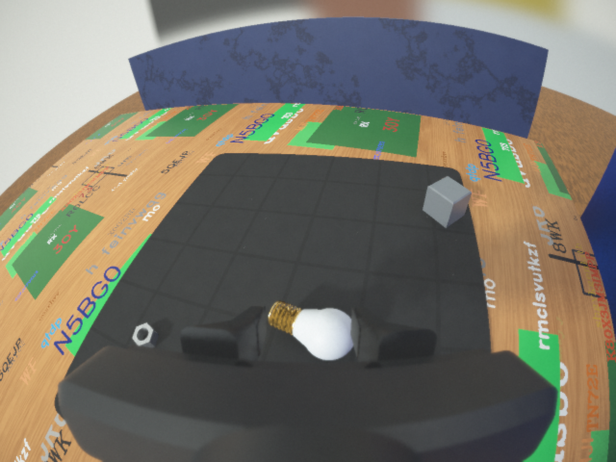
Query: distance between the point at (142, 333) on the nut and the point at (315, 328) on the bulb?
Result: 12.7 cm
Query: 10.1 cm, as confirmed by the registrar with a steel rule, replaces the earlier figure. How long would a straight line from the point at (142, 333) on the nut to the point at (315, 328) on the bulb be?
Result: 10.1 cm
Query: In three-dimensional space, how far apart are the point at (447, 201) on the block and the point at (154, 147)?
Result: 33.9 cm
